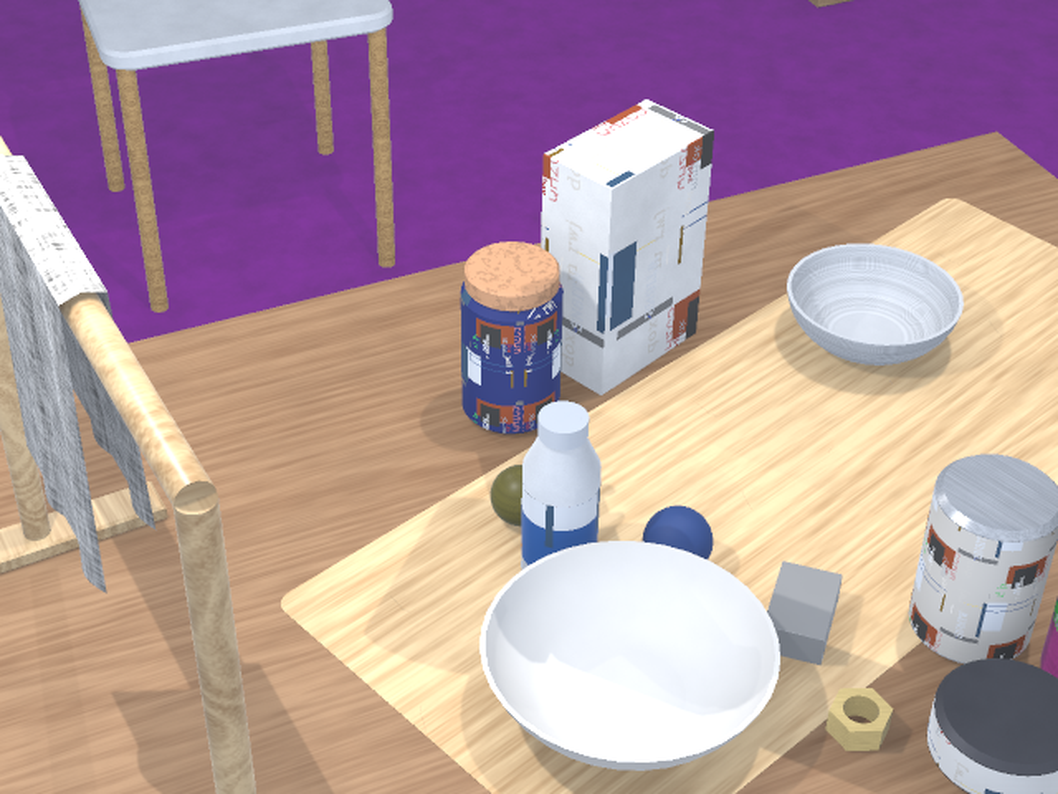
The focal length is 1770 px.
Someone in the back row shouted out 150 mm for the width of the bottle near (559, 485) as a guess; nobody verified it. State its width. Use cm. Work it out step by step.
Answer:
Distance: about 105.8 cm
Edges: (522, 485), (598, 487)
Apparent span = sqrt((598 - 522)^2 + (487 - 485)^2) = 76 px
Real span = distance * apparent span / focal length = 105.8 * 76 / 1770 = 4.5 cm
